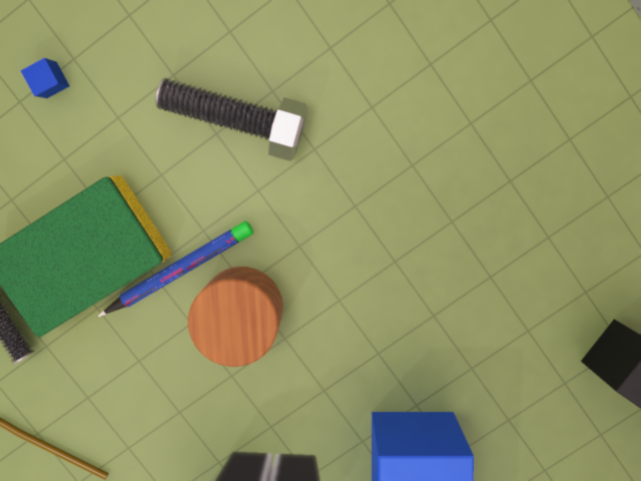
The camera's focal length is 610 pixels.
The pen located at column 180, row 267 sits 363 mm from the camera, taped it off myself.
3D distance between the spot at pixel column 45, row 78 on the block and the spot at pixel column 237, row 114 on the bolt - 110 mm.
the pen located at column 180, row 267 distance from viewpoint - 363 mm.
